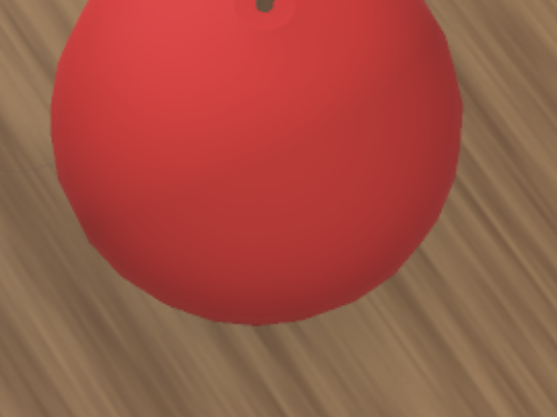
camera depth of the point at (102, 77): 47 cm
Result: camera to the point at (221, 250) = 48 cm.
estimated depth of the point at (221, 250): 48 cm
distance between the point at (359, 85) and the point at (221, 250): 3 cm
